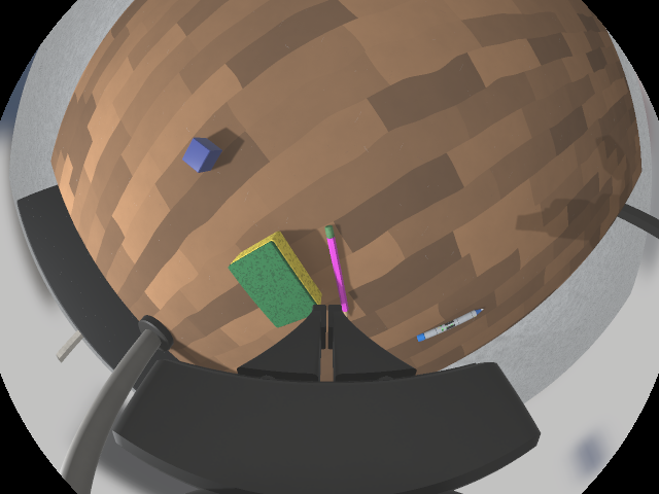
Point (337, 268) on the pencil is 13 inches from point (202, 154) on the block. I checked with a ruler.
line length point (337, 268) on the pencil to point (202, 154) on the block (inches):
13
